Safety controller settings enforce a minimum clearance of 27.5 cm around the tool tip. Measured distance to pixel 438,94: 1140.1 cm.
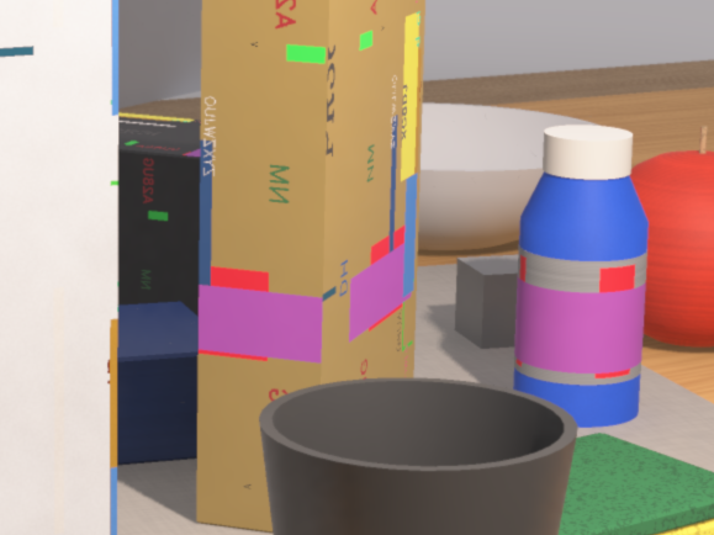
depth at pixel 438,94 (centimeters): 1140.1
